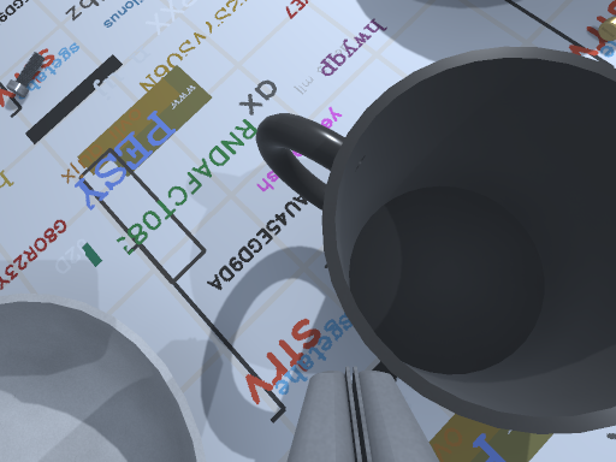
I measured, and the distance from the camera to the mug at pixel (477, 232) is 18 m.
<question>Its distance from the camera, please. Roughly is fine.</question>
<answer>18 m can't be right. It looks like about 18 centimetres.</answer>
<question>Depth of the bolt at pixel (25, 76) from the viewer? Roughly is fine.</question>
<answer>22 centimetres</answer>
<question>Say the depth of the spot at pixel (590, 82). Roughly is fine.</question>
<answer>10 centimetres</answer>
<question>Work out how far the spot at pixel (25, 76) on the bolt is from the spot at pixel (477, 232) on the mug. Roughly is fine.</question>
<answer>24 centimetres</answer>
